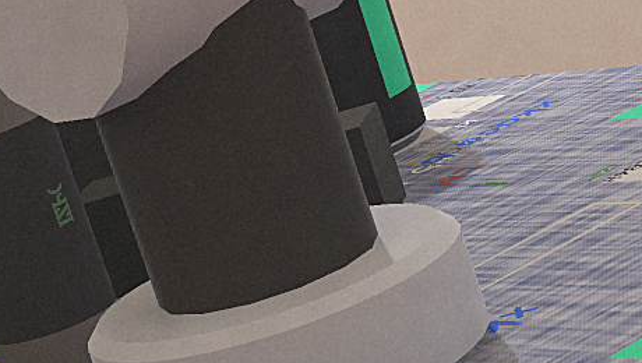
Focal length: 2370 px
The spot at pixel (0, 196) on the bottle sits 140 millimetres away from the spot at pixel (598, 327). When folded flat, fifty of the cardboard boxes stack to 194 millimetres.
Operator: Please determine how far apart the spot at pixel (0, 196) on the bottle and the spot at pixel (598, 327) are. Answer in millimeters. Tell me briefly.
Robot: 140 millimetres, going by the figure you gave.
